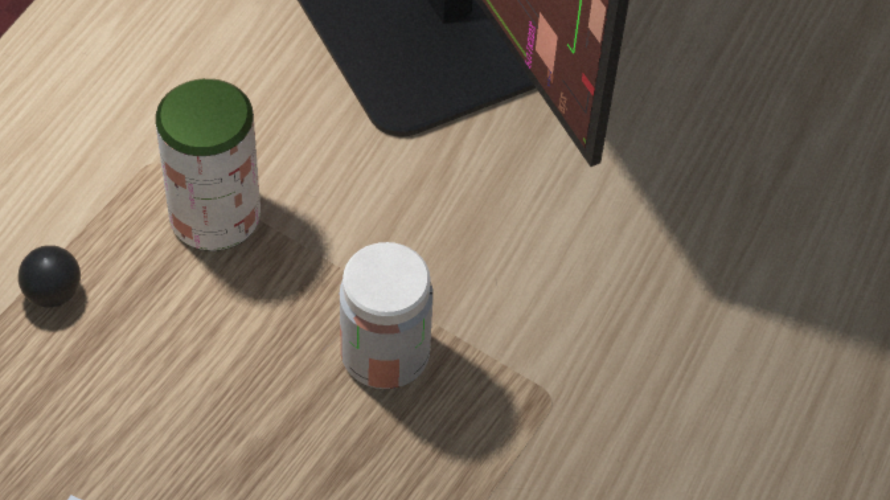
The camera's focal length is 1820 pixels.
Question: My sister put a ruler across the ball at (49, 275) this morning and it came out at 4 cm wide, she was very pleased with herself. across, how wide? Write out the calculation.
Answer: True size = 4.0 cm (given)
Answer: 4.0 cm
